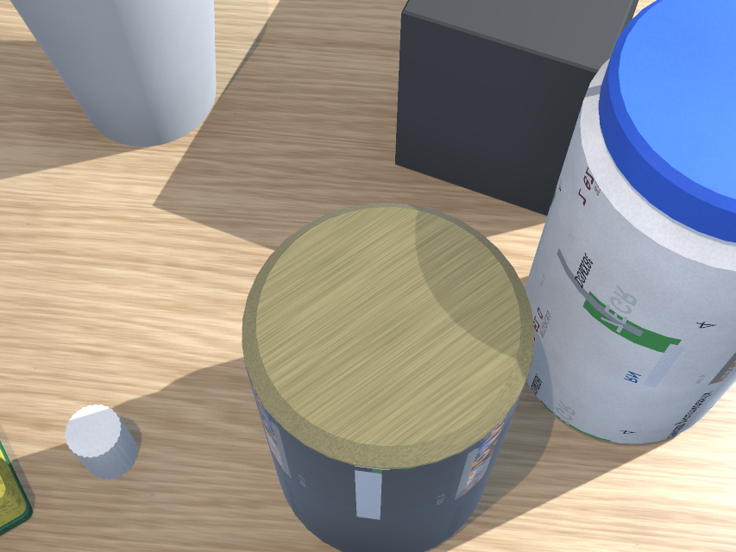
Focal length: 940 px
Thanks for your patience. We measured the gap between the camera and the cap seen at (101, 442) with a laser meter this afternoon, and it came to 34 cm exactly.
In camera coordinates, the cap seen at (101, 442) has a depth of 34 cm.
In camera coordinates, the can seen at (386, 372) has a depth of 25.2 cm.
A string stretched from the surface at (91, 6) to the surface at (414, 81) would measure 12.5 cm.
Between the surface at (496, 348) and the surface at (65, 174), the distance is 25.3 cm.
